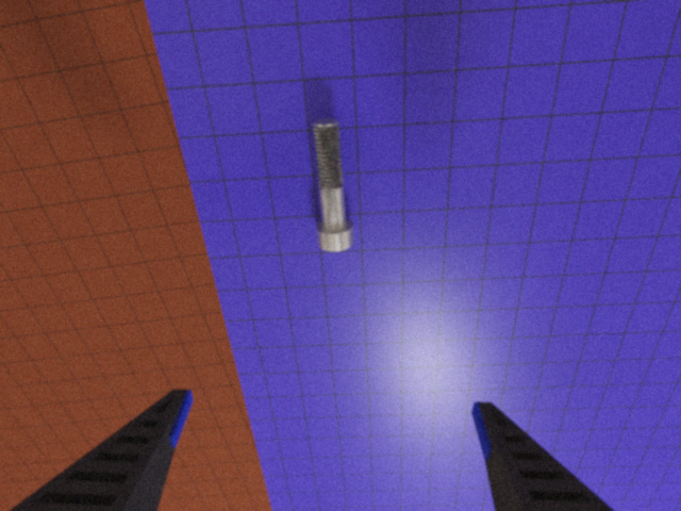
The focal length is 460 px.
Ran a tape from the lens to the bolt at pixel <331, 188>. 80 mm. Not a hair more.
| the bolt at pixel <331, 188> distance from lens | 80 mm |
